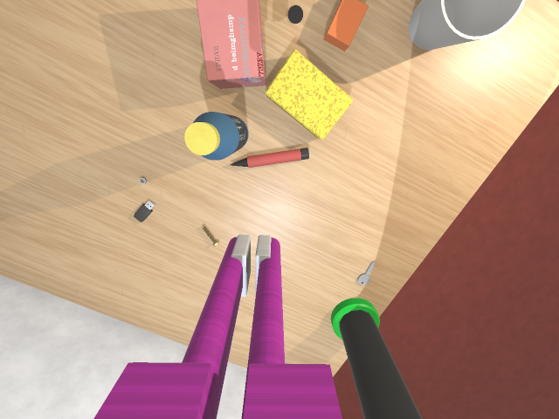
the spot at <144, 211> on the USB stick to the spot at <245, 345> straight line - 0.33 metres
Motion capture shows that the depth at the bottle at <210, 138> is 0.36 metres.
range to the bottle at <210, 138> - 0.36 metres
